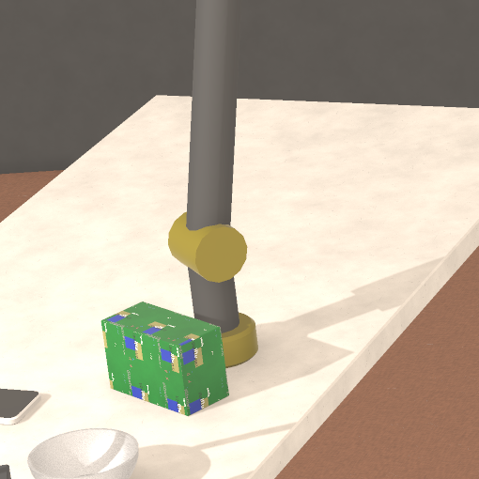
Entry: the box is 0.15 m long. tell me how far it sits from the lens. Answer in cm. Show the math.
Real span: about 15.0 cm, as given
Edges: (104, 338), (226, 379)
Span in the image = sqrt((226 - 104)^2 + (379 - 338)^2) = 129 px
Focal length: about 3220 px
Depth = focal length * real span / span in the image = 3220 * 15.0 / 129 = 374.4 cm
